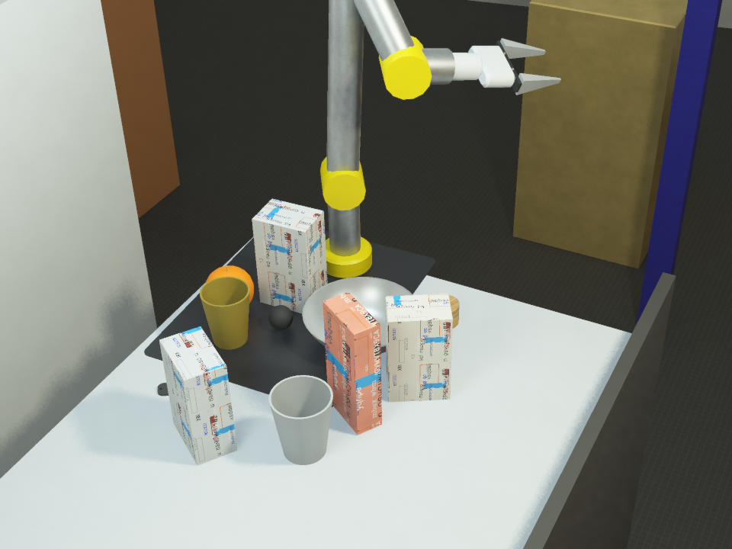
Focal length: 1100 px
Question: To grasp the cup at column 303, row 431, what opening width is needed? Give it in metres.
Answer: roughly 0.08 metres

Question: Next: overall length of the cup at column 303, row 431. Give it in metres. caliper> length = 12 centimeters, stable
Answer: 0.12 metres

